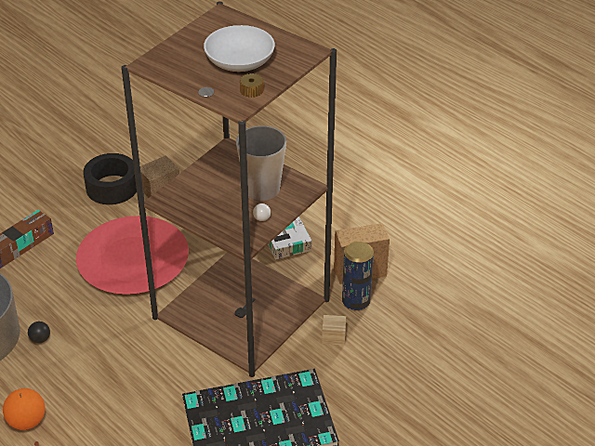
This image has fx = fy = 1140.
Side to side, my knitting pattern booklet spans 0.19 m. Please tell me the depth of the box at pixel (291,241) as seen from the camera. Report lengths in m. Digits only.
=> 2.21
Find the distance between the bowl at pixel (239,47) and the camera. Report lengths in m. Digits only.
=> 1.75
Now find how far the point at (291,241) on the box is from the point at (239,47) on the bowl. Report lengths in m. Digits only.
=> 0.56
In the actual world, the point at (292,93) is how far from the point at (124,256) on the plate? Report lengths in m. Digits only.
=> 0.63
